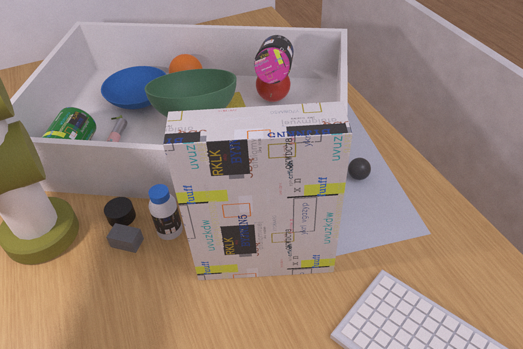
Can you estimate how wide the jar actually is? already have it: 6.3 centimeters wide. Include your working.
Actual size = 6.3 cm, as given
There's nothing to calculate: the width is 6.3 cm.
